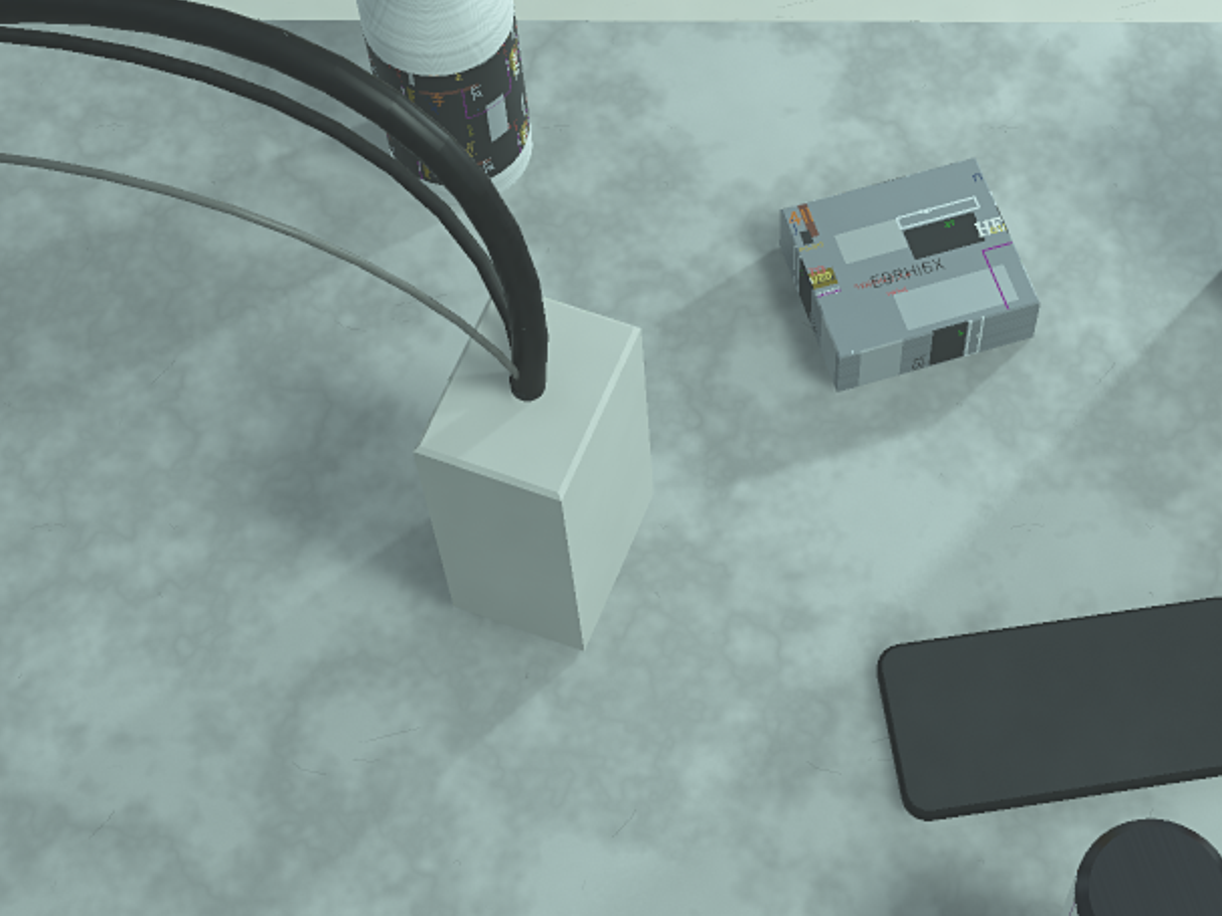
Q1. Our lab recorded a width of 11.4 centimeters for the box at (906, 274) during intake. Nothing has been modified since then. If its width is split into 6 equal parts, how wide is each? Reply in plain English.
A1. It works out to 1.9 centimeters.

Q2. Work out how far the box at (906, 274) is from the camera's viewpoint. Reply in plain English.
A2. Along the camera's viewing axis, the box at (906, 274) is 123.1 centimeters out.

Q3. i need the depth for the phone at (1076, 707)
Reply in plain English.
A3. Along the camera's viewing axis, the phone at (1076, 707) is 114.6 centimeters out.

